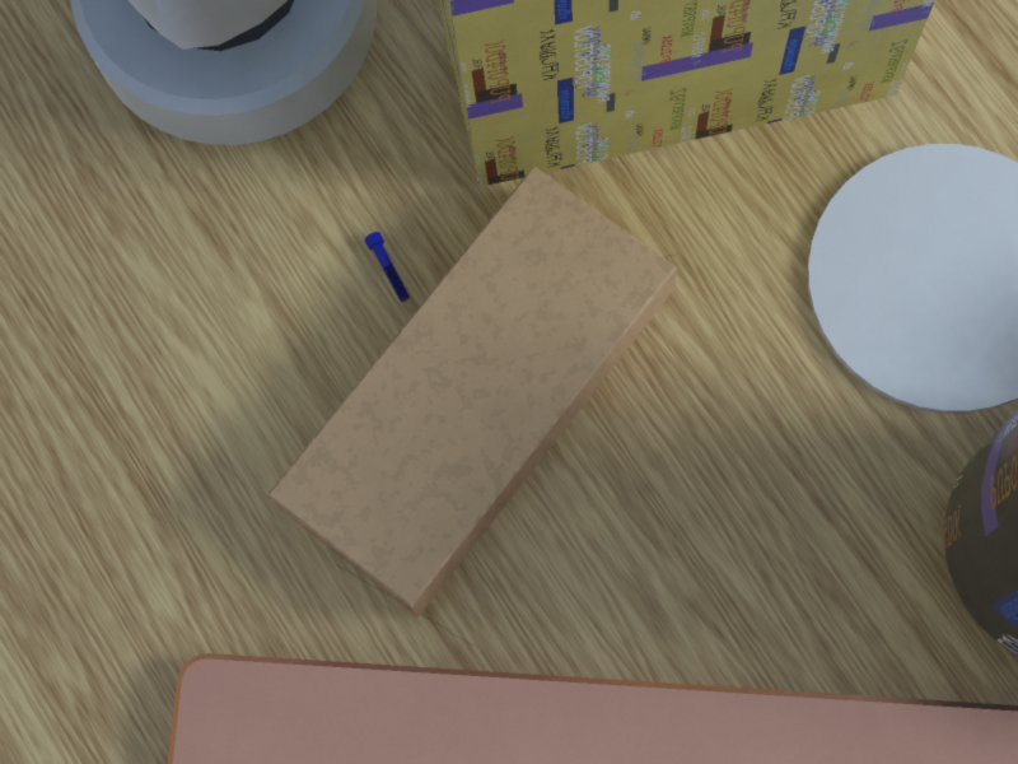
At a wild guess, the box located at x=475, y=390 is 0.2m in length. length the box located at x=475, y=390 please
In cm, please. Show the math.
Depth ≈ 60.0 cm
Opposite edges: (342, 556), (606, 217)
Span in pixels = √((606 − 342)² + (556 − 217)²) = 430 px
Focal length ≈ 1840 px
Actual span = depth × span in pixels ÷ focal length = 60.0 × 430 ÷ 1840 = 14.0 cm
